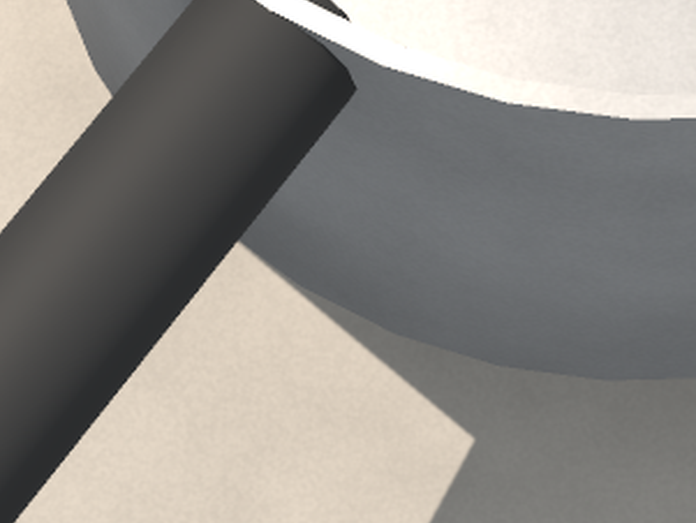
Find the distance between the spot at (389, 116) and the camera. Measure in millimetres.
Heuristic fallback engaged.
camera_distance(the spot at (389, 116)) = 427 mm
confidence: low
561 mm
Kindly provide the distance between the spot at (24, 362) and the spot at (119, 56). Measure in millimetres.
106 mm
